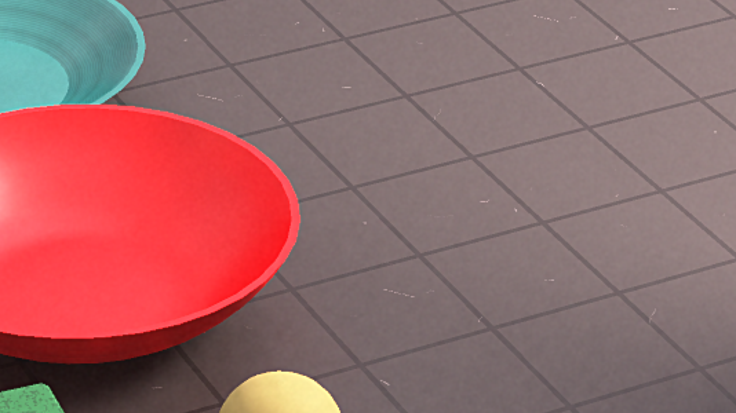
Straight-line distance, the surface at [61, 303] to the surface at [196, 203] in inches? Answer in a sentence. It comes to 2.8 inches.
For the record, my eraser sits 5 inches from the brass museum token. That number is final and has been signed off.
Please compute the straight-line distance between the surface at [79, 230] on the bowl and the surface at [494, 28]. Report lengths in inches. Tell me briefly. About 9.4 inches.
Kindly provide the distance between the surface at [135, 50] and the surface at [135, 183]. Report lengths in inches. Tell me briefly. Close to 3.7 inches.
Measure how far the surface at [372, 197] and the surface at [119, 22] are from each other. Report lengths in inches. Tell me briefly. About 5.8 inches, straight-line.
